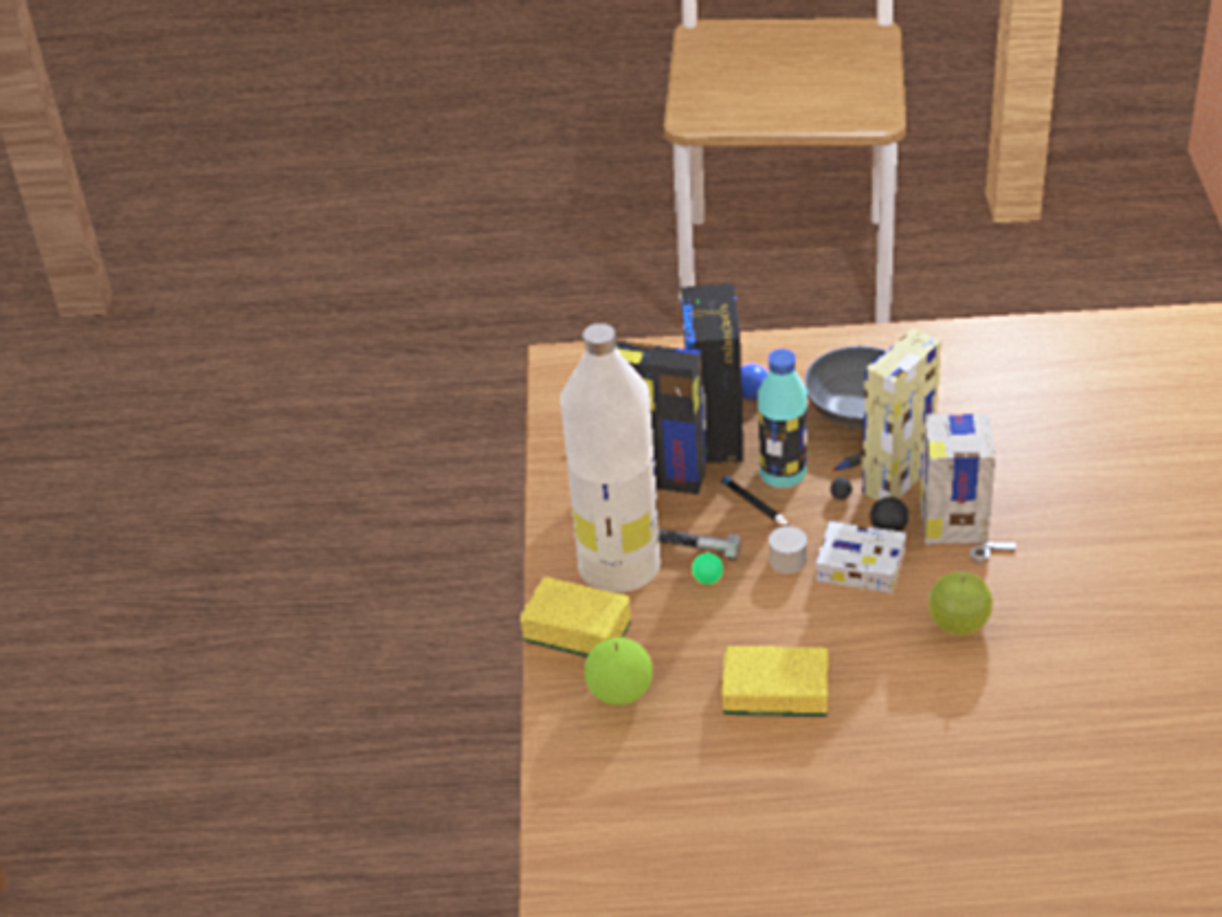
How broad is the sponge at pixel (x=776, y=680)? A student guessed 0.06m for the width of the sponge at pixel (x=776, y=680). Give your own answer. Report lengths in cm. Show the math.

Depth ≈ 194.3 cm
Edges: (775, 647), (775, 715)
Apparent size = 715 - 647 = 68 px
Focal length ≈ 1960 px
True size = depth * apparent size / focal length = 194.3 * 68 / 1960 = 6.7 cm
